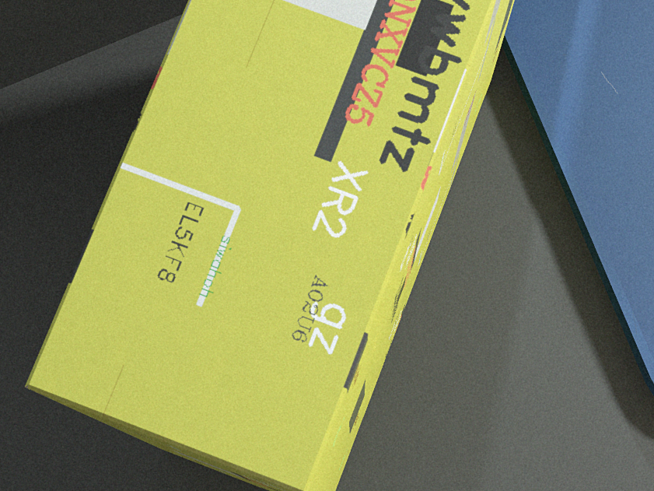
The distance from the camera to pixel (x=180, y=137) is 306 millimetres.
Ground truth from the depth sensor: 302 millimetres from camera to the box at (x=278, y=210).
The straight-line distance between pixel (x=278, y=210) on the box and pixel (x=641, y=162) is 249 millimetres.
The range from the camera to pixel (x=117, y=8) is 507 millimetres.
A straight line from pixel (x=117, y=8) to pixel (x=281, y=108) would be 217 millimetres long.
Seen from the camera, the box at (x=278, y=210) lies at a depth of 302 millimetres.
